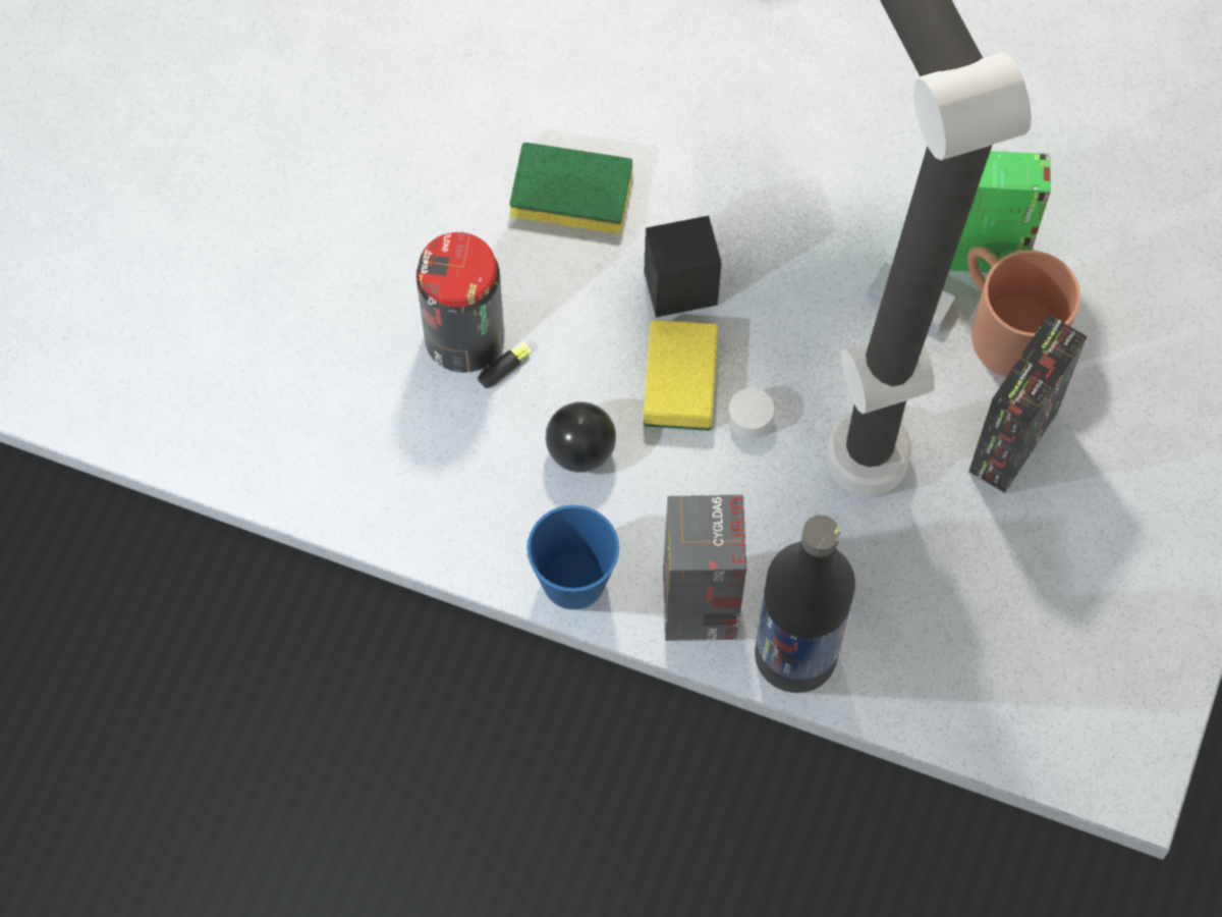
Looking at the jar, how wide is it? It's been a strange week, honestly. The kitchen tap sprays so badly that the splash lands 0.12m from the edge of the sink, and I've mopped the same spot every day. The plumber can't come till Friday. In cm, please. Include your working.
Distance from the camera ≈ 243.1 cm
Opposite edges: (420, 306), (501, 297)
Size in the image = √((501 − 420)² + (306 − 297)²) = 81 px
Focal length ≈ 2660 px
Real size = distance from the camera × size in the image ÷ focal length = 243.1 × 81 ÷ 2660 = 7.4 cm
